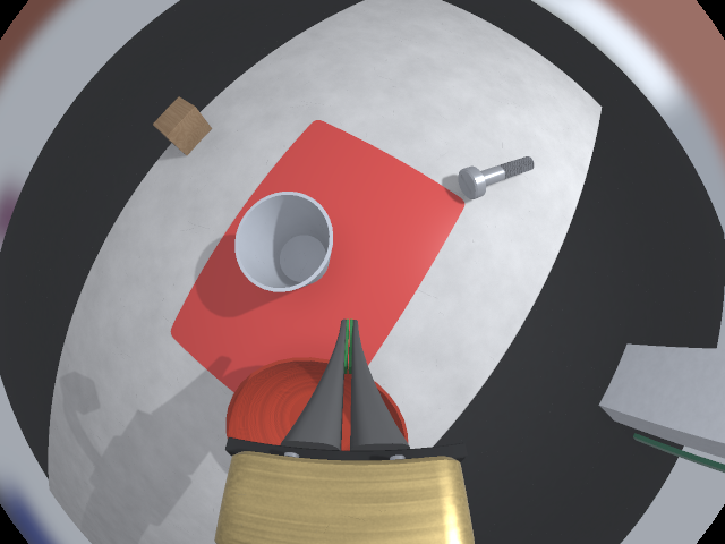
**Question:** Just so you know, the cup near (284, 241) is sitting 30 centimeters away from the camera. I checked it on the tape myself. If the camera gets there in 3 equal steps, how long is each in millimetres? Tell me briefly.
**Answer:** That would be 100 millimetres.

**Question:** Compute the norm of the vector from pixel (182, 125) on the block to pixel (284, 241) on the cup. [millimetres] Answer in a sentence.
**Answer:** The segment joining pixel (182, 125) on the block and pixel (284, 241) on the cup has a length of 241 millimetres.

